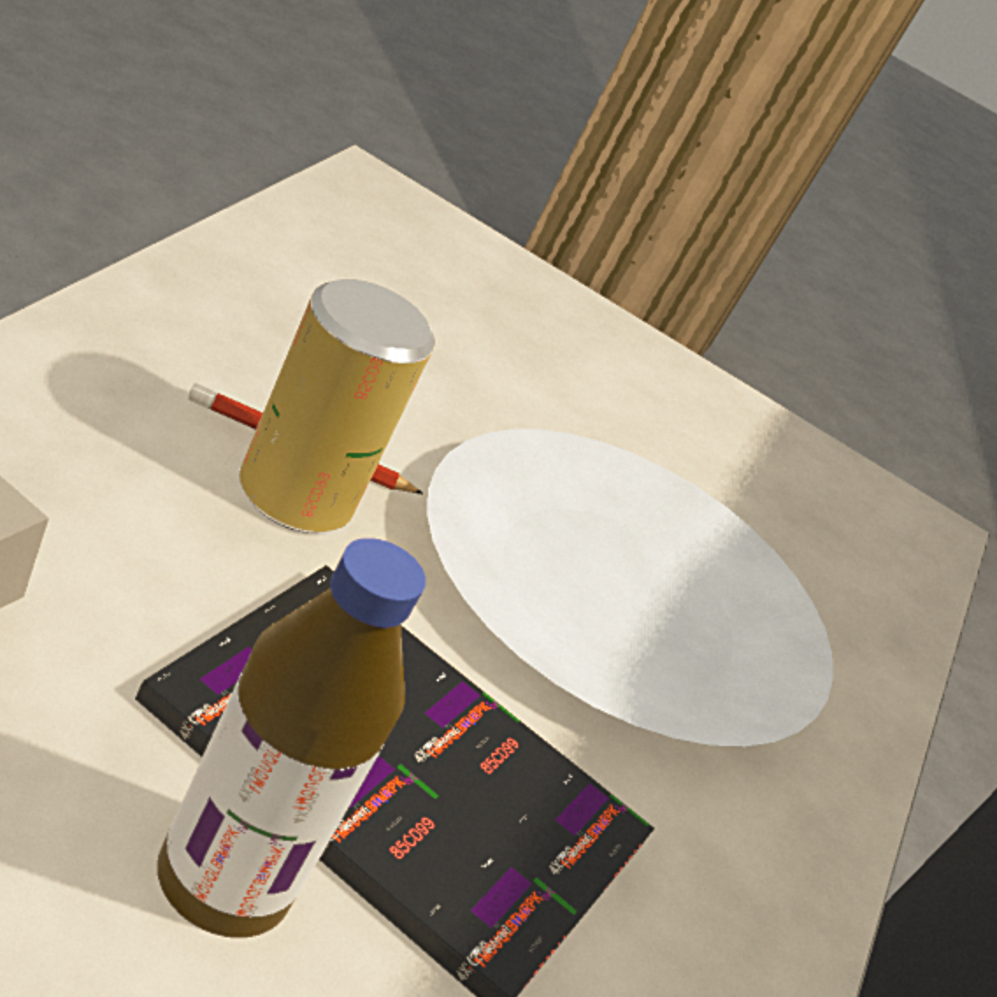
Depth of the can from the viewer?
747 millimetres
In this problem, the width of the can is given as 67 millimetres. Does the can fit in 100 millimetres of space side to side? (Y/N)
Y
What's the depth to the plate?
923 millimetres
